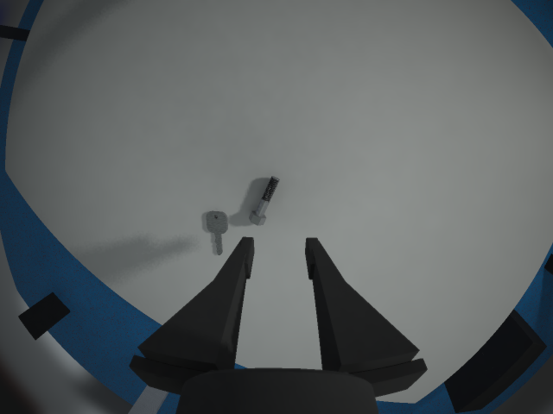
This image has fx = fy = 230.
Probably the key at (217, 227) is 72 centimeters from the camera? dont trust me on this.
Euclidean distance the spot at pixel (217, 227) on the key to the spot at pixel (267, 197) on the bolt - 5.9 centimeters.
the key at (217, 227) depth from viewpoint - 20.8 centimeters.
